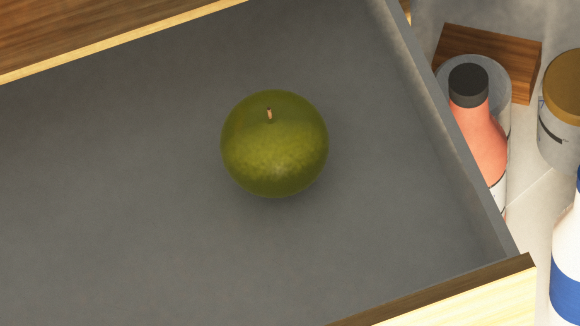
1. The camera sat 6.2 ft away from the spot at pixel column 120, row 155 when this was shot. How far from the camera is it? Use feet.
6.2 ft.
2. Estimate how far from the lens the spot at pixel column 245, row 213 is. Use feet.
6.1 ft.
